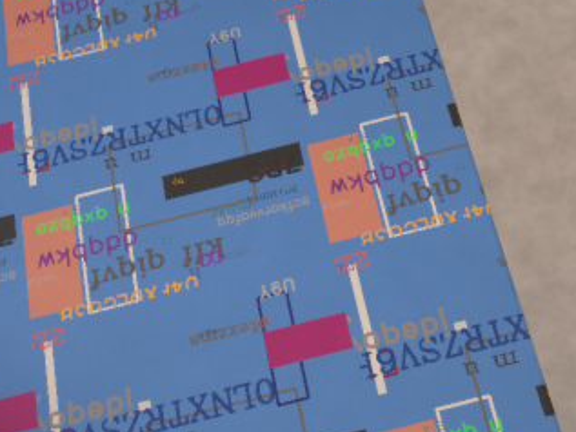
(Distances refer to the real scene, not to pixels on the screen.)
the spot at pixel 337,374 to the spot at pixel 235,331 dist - 0.05 m.
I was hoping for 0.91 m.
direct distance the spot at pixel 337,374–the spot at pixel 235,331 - 0.05 m.
